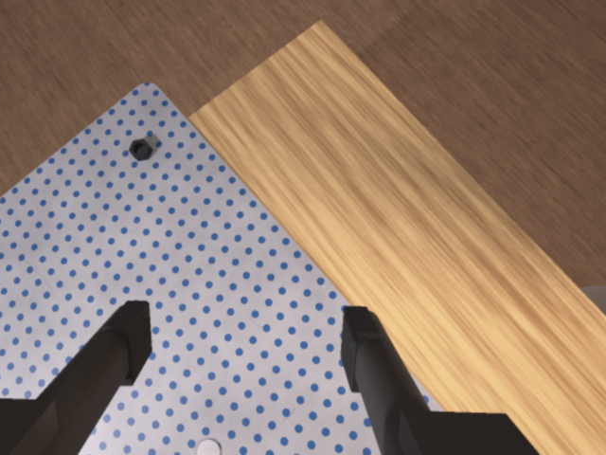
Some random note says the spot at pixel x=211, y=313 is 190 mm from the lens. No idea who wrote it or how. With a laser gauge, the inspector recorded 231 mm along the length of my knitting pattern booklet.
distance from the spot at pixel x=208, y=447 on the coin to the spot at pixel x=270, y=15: 1279 mm
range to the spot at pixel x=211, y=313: 349 mm
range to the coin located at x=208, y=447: 325 mm
